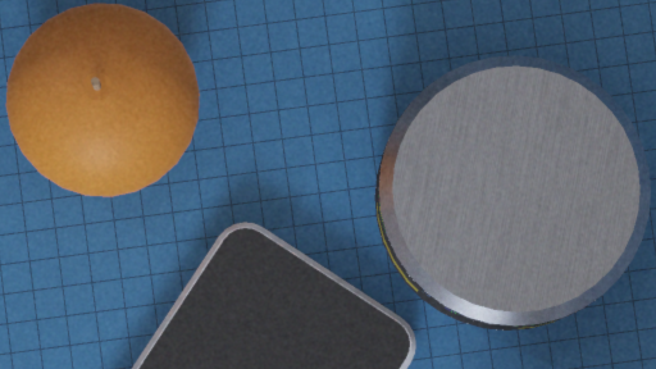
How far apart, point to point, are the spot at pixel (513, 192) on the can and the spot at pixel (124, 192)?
Roughly 12.1 cm in a straight line.

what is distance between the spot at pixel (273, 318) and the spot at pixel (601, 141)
Estimated: 11.8 cm.

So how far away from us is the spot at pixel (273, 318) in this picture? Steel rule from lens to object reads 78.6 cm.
Based on your figure, 78.6 cm.

